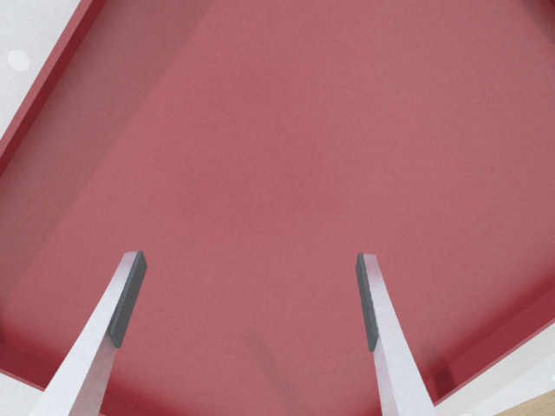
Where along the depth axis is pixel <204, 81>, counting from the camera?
Approximately 5.2 in.
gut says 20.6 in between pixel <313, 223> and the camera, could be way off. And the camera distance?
Approximately 6.2 in.
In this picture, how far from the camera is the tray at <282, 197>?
Approximately 6 in.
